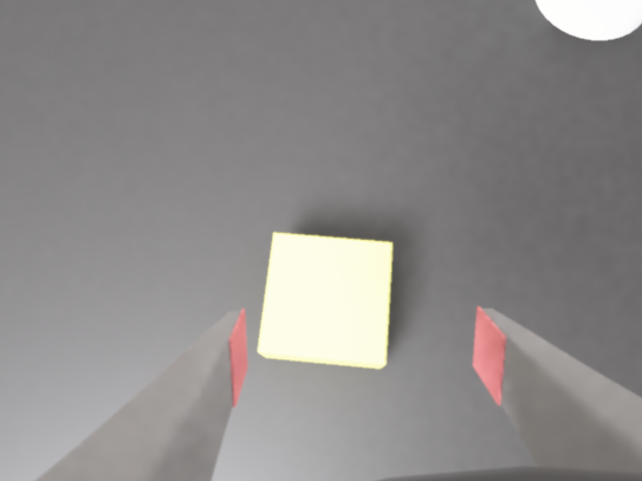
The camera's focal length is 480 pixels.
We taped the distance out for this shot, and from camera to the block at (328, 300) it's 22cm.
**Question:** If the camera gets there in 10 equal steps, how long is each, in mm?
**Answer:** 22 mm

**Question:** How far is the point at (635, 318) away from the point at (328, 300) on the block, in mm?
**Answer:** 157 mm

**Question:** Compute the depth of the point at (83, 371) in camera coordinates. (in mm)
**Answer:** 241 mm

